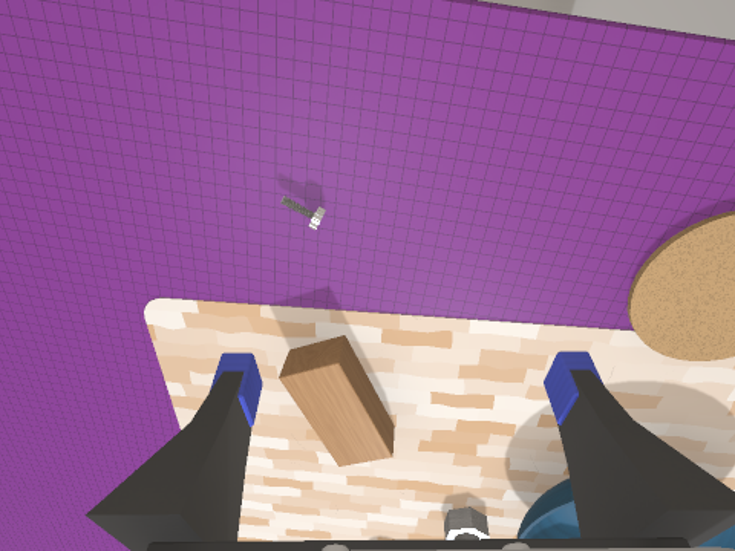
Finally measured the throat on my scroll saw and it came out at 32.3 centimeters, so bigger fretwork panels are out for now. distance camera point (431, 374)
Approx. 27.6 centimeters

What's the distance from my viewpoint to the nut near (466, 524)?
Approx. 33.5 centimeters

